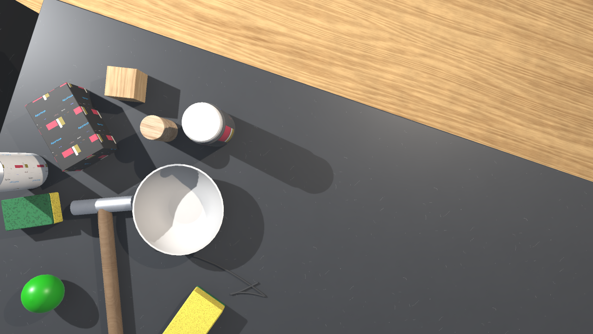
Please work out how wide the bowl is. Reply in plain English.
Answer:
I'd say 158 mm.
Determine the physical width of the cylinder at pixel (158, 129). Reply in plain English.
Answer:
Around 39 mm across.
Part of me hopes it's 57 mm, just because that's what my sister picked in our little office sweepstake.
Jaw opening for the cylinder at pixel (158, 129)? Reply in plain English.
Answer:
Approximately 39 mm.
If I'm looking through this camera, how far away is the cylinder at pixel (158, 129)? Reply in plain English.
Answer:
Looks like 674 mm.
